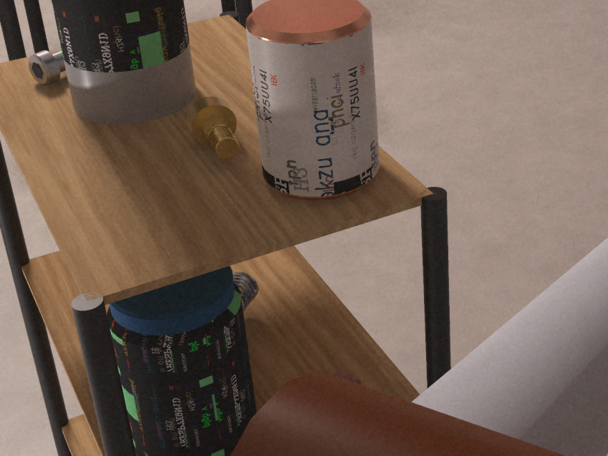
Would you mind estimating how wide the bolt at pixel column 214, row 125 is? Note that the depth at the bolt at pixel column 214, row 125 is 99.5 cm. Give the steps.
Depth = 99.5 cm, as given
Opposite edges: (196, 140), (235, 117)
Span in pixels = √((235 - 196)² + (140 - 117)²) = 45 px
Focal length ≈ 1100 px
Real span = depth × span in pixels / focal length = 99.5 × 45 / 1100 = 4.1 cm
